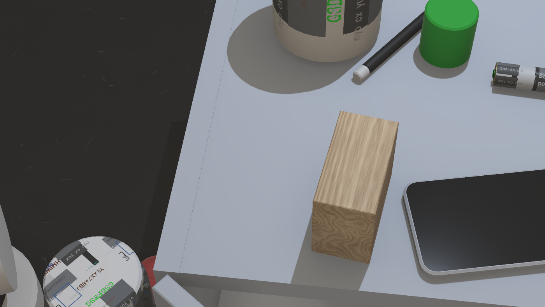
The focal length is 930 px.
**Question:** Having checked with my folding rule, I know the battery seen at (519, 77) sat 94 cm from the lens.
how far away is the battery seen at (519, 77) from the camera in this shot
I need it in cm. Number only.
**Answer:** 94

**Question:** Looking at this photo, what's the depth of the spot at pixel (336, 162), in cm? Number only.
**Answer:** 80.4

